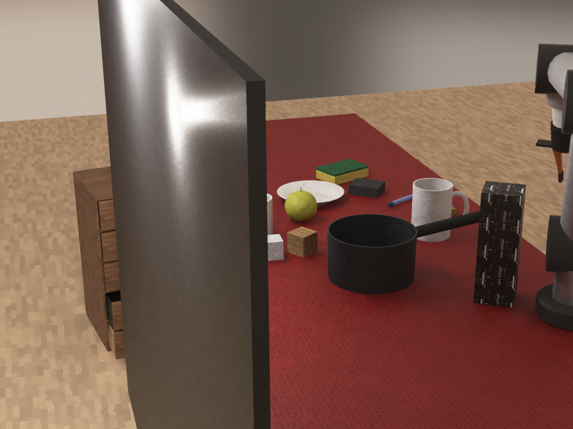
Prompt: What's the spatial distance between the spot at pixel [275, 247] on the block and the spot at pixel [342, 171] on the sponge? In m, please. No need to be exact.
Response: 0.5

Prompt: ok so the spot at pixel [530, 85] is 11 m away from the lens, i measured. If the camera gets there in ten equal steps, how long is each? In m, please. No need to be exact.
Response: 1.1

